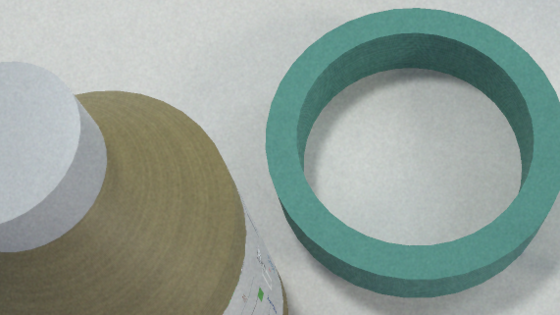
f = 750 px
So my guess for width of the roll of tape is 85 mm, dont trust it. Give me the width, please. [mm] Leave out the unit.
96
